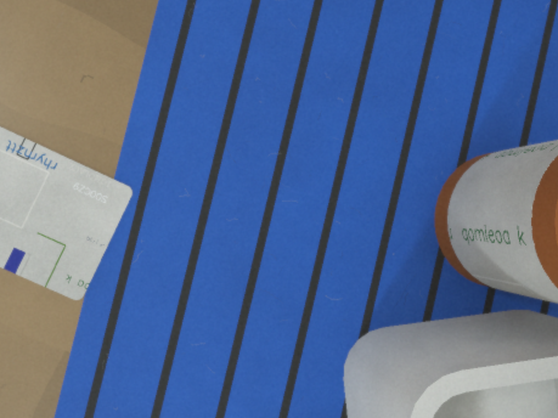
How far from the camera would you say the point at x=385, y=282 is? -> 0.304 m.
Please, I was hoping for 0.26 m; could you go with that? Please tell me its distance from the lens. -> 0.304 m.
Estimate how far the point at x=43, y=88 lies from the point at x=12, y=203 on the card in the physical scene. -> 0.051 m.
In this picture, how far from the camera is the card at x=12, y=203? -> 0.278 m.
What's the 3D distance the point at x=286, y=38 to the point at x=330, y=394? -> 0.162 m.
